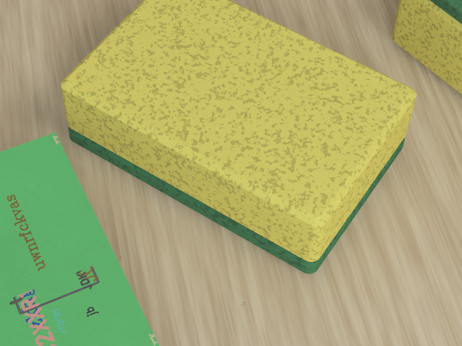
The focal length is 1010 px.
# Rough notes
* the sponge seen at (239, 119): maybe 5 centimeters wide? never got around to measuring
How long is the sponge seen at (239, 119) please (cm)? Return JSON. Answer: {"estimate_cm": 9.6}
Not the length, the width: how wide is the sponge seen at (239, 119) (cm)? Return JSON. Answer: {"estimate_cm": 6.5}
